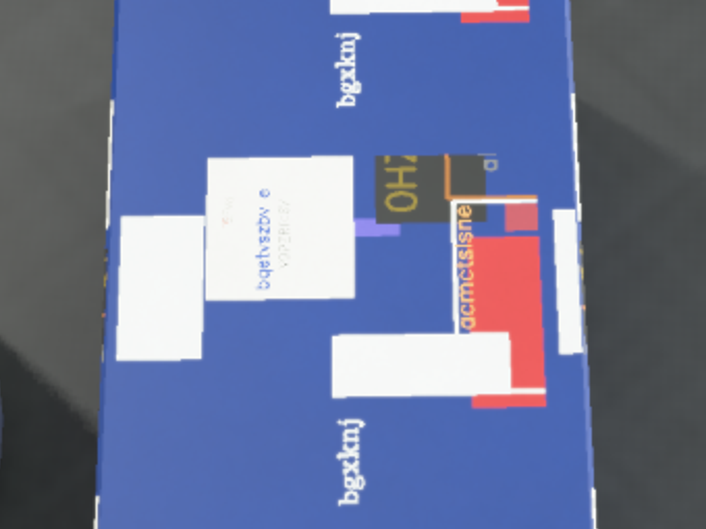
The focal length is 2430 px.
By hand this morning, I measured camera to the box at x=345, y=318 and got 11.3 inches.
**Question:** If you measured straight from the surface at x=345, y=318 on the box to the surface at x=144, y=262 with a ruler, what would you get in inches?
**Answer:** 1 inch

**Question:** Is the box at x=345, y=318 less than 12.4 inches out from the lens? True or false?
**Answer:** True

